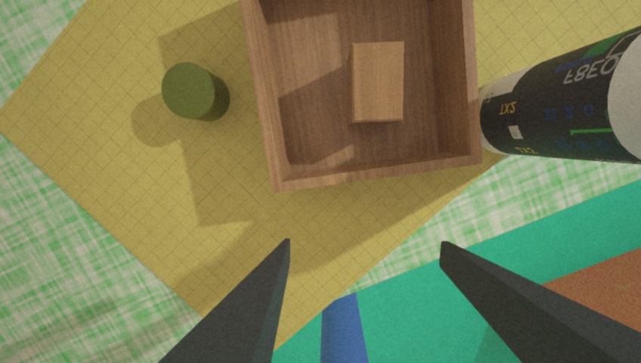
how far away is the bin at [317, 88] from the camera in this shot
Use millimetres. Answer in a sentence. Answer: I'd estimate 217 mm.
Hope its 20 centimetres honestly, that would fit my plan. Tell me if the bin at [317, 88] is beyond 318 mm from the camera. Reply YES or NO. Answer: NO
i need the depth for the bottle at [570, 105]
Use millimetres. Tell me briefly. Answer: Somewhere near 128 mm.
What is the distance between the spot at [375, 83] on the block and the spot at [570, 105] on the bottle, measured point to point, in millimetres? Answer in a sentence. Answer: It's about 100 mm.
